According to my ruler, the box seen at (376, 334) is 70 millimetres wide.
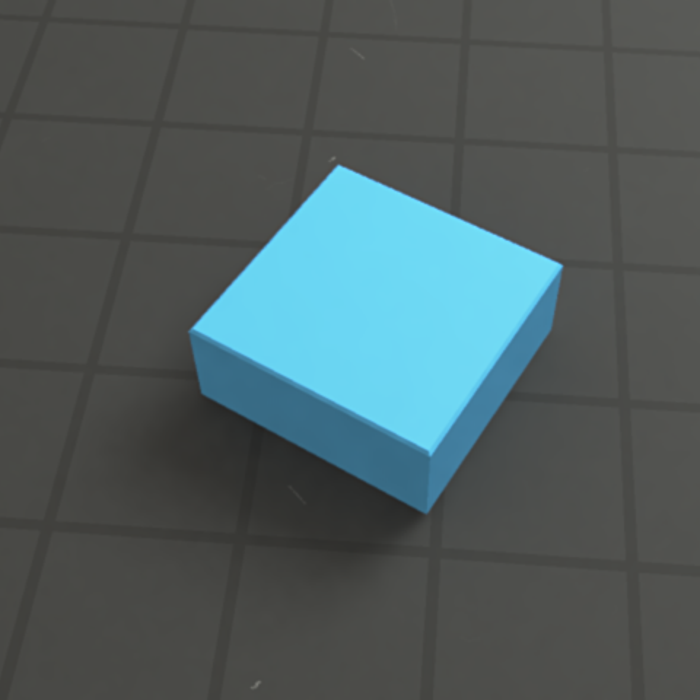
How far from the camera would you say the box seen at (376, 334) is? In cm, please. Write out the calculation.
Physical span ≈ 7.0 cm, as given
Edge pixels: (252, 260), (505, 396)
Apparent span = √((505 - 252)² + (396 - 260)²) = 287 px
Focal length ≈ 1220 px
Distance from the camera = focal length · physical span / apparent span = 1220 · 7.0 / 287 = 29.8 cm
